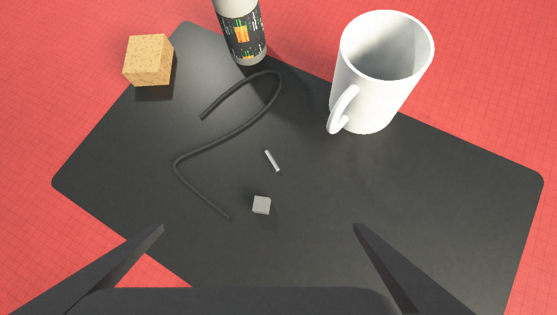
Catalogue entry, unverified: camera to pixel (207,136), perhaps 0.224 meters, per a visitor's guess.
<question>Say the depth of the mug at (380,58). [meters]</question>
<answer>0.326 meters</answer>
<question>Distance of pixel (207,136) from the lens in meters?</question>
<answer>0.361 meters</answer>
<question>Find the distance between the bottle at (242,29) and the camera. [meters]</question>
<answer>0.329 meters</answer>
